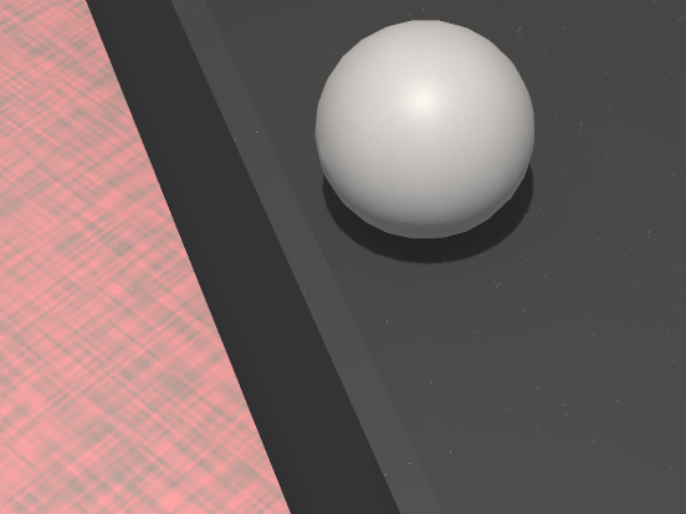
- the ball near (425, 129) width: 6.5 cm
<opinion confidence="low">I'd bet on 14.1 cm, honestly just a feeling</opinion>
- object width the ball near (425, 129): 6.5 cm
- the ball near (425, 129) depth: 53.6 cm
